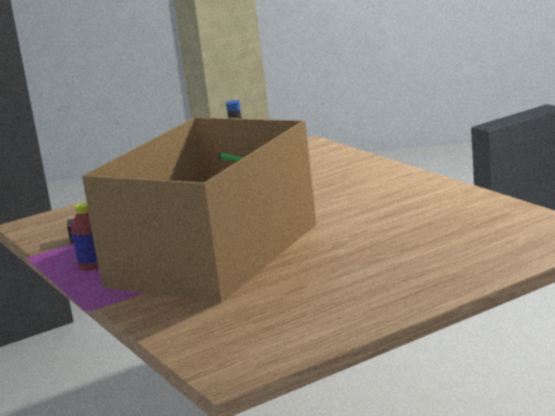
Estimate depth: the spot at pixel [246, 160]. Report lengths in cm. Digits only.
188
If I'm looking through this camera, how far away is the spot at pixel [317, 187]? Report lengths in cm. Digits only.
237
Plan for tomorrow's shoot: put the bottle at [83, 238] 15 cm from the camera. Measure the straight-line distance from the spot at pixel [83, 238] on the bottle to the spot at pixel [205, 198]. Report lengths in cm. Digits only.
36
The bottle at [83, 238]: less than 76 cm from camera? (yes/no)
No
